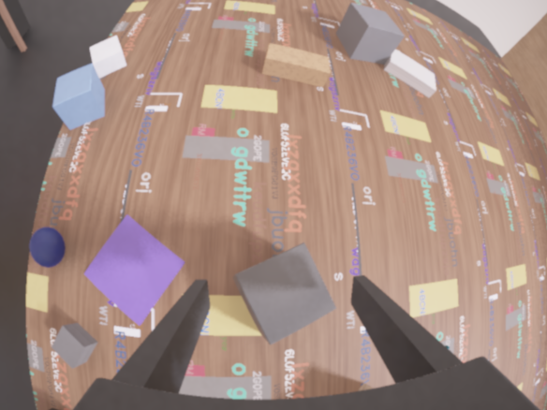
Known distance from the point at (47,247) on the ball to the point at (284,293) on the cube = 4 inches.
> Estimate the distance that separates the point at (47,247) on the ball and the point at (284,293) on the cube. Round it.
4 inches
